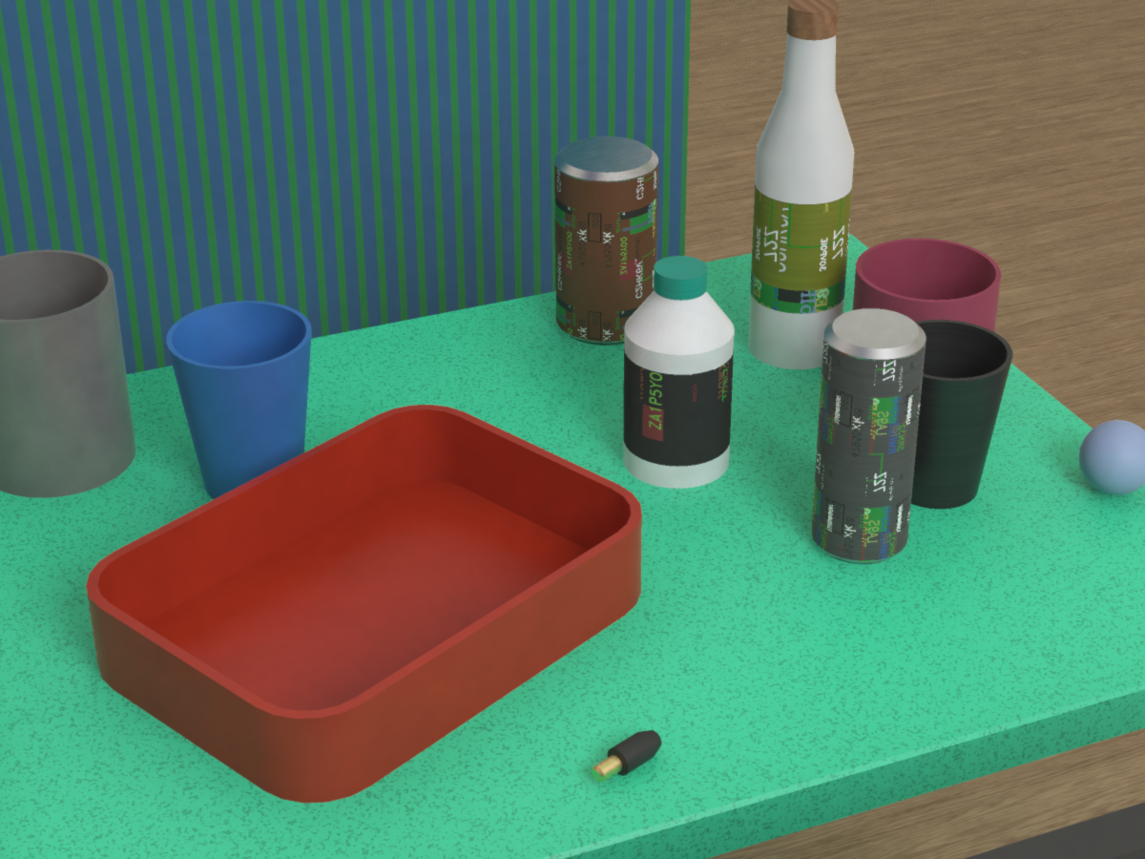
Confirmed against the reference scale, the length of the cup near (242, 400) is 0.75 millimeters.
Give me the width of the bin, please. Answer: Around 270 millimeters.
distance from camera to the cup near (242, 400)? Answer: Around 1143 millimeters.
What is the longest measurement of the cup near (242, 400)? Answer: Roughly 102 millimeters. The 0.75 millimeters figure must have the wrong number or unit.
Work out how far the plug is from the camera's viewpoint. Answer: Around 980 millimeters.
